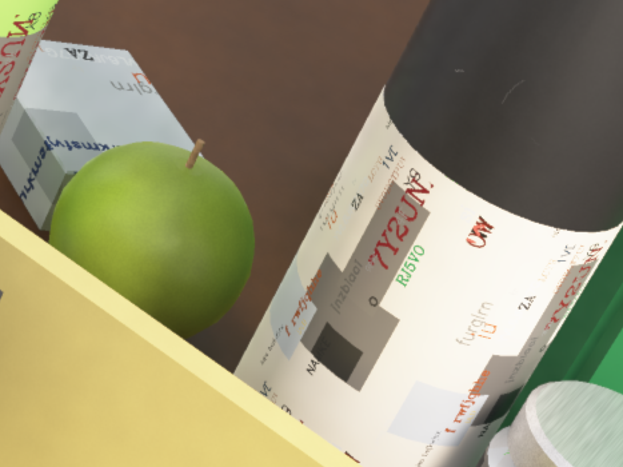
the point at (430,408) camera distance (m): 0.616
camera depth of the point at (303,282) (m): 0.626
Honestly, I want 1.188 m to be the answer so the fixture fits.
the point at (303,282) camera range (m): 0.626
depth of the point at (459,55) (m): 0.578
